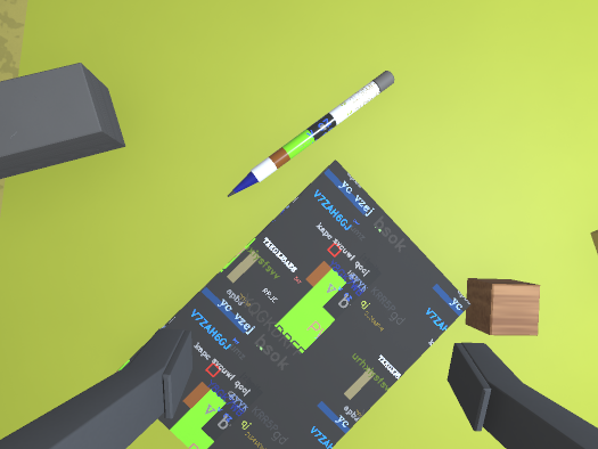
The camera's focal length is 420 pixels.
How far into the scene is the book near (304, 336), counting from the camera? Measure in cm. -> It's roughly 25 cm from the lens.
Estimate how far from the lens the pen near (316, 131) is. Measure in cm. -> 25.5 cm or so.
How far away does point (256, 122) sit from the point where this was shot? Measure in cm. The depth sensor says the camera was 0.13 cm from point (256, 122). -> That 0.13 cm doesn't fit this picture. I'd estimate 26 cm.
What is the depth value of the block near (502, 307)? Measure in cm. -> Roughly 24.3 cm from the viewpoint.
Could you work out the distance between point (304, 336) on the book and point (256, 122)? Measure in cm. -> roughly 13.4 cm
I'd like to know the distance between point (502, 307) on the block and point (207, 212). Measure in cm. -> Roughly 18.5 cm.
